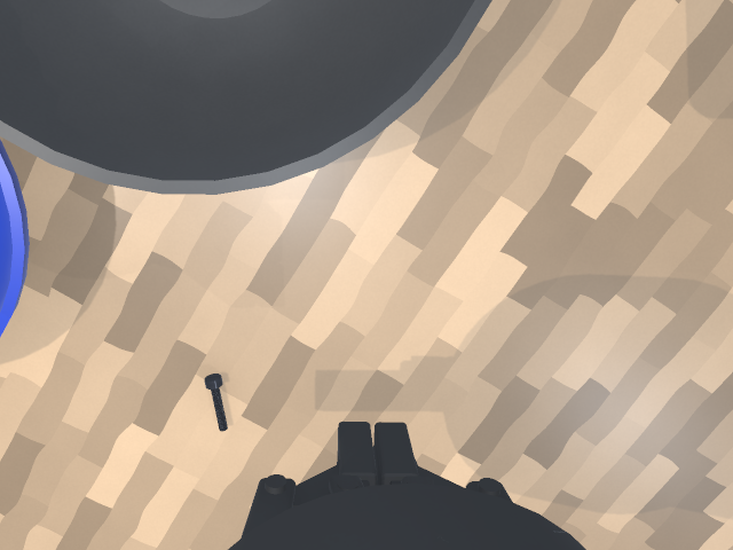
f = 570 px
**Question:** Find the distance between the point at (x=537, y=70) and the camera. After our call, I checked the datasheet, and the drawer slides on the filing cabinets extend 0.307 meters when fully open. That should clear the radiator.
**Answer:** I'd say 0.169 meters.

